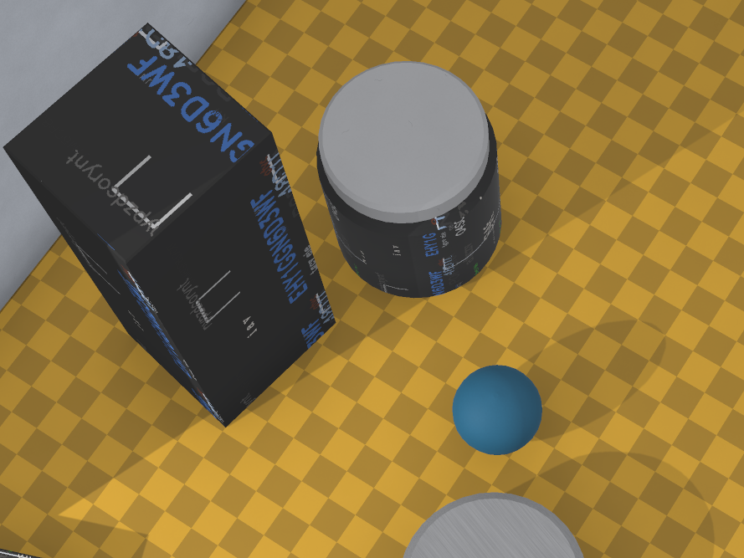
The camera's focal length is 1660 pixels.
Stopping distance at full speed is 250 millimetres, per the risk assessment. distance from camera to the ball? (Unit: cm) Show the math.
Real size: about 4.1 cm
Edges: (465, 378), (528, 442)
Size in pixels = sqrt((528 - 465)^2 + (442 - 378)^2) = 90 px
Distance = focal length * real size / size in pixels = 1660 * 4.1 / 90 = 75.6 cm
